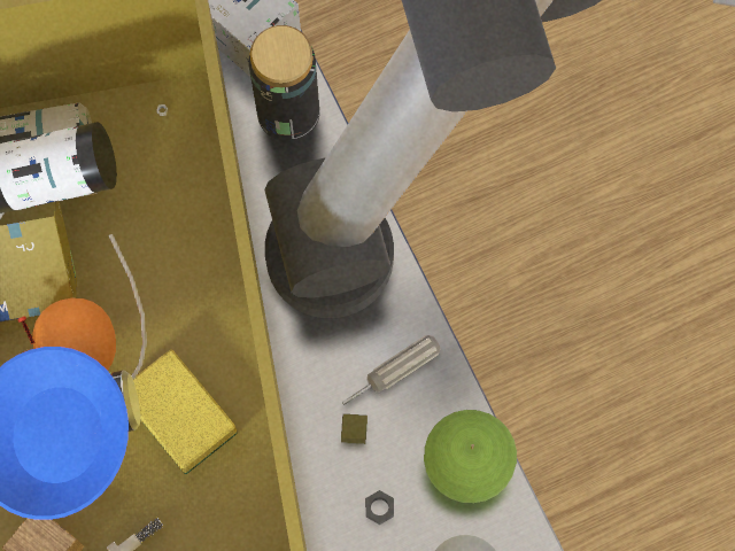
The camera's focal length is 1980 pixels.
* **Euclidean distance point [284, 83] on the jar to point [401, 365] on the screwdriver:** 28 cm
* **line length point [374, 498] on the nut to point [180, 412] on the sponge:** 19 cm
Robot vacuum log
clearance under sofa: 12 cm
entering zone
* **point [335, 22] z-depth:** 272 cm
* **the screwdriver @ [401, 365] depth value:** 182 cm
